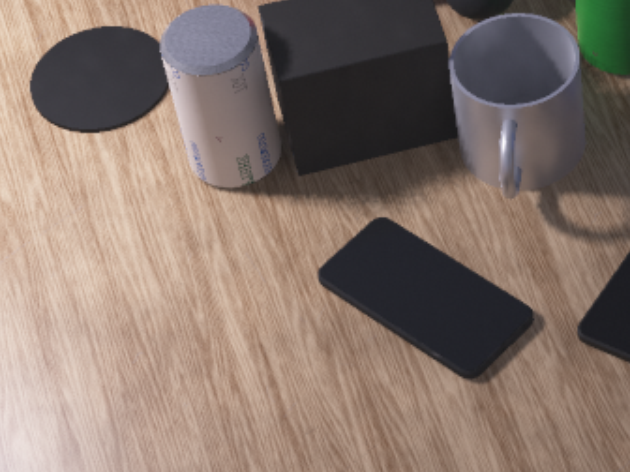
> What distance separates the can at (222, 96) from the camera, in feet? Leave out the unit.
5.3
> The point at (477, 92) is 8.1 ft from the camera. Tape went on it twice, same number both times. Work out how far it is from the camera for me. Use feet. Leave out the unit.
8.1
